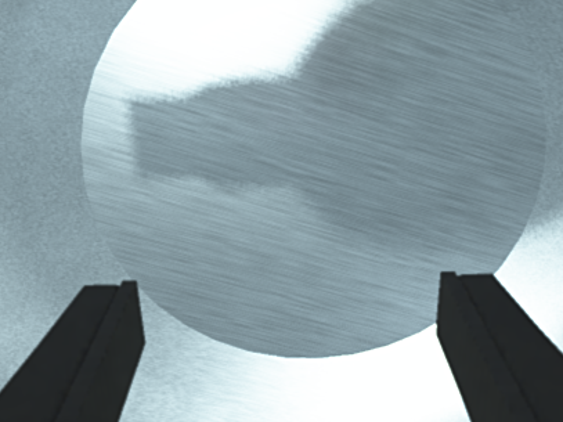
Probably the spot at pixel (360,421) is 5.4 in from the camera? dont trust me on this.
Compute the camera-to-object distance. Looks like 7.4 in.
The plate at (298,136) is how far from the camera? Maybe 6.1 in.
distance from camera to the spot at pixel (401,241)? About 6.7 in.
